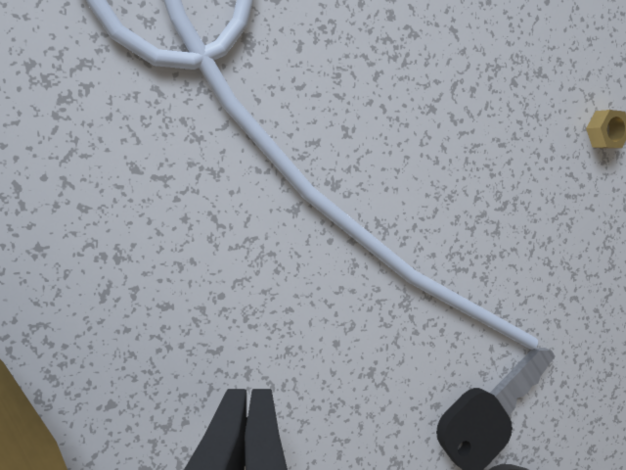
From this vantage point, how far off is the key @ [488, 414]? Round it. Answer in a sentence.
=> In camera coordinates, the key @ [488, 414] has a depth of 0.16 m.
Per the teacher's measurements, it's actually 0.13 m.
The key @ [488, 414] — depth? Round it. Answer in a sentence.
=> The z-distance from the camera to the key @ [488, 414] is 0.13 m.
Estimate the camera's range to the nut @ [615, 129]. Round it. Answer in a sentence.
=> Measured from the camera, the nut @ [615, 129] is 0.14 m away.
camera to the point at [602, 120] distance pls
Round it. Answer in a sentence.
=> The point at [602, 120] has a depth from the camera of 0.13 m.
